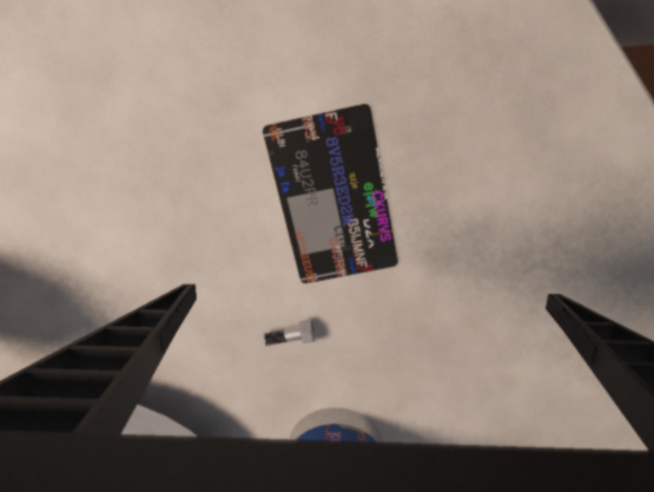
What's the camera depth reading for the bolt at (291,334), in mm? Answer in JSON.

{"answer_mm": 275}

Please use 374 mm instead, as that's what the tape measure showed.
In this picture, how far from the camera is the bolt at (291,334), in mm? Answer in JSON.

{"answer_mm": 374}

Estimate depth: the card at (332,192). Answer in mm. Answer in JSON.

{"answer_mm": 350}

